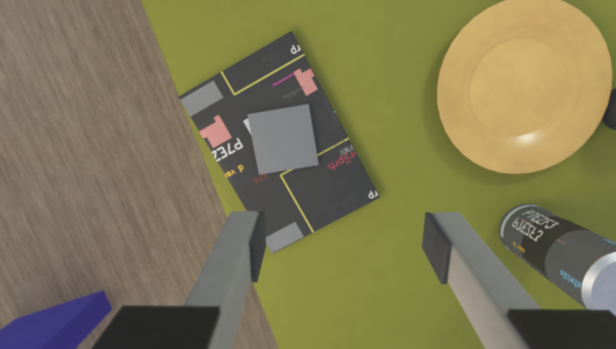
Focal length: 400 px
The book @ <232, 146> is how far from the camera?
38.2 centimetres.
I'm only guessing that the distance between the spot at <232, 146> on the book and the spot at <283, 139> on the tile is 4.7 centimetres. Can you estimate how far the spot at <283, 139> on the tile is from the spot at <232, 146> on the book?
5 centimetres.
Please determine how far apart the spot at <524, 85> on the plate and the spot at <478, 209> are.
12.8 centimetres.
